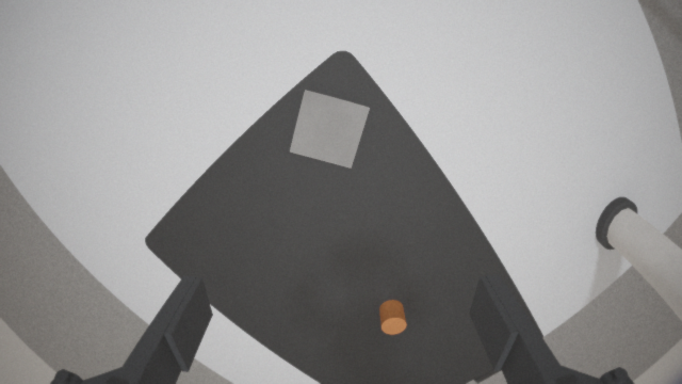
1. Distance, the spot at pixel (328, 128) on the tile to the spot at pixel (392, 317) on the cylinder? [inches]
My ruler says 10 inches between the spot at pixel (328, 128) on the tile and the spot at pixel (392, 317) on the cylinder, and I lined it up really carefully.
10
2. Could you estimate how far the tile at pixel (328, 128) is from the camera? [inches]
13.2
